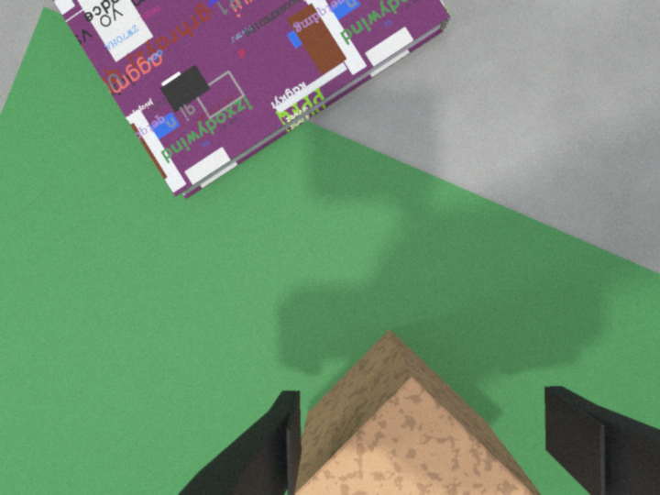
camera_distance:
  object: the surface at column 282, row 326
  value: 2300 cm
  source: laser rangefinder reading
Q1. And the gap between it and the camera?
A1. Roughly 20.5 cm. The 2300 cm figure must have the wrong number or unit.

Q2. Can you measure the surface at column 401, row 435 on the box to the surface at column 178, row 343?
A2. 13.4 cm.

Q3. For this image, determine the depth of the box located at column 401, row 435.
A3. 13.1 cm.

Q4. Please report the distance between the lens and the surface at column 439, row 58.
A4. 20 cm.

